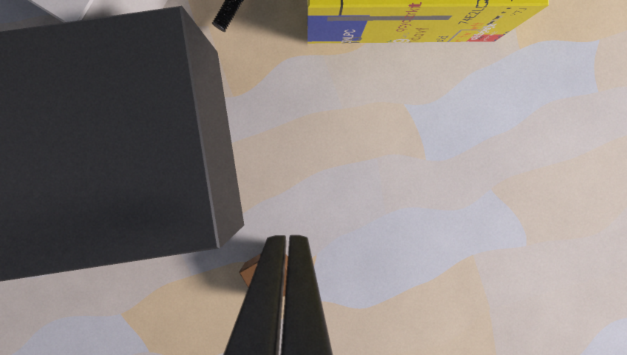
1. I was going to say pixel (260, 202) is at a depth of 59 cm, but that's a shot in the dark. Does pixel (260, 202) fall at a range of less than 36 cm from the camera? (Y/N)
Y
